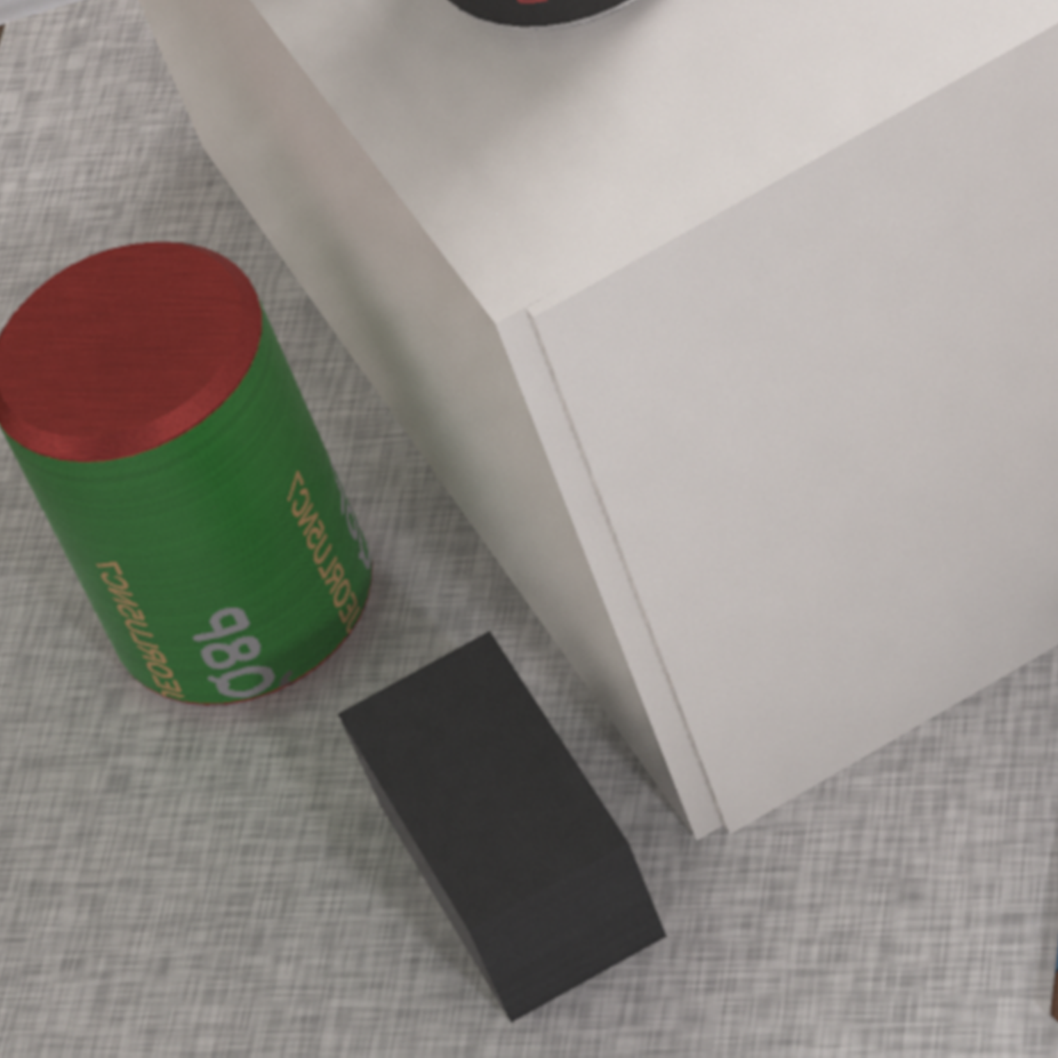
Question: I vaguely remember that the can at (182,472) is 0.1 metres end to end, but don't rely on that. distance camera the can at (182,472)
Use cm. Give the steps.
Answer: Actual size: about 12.6 cm
Edge pixels: (78, 260), (290, 683)
Size in the image = sqrt((290 - 78)^2 + (683 - 260)^2) = 473 px
Focal length: about 4530 px
Distance from the camera = focal length * actual size / size in the image = 4530 * 12.6 / 473 = 120.7 cm
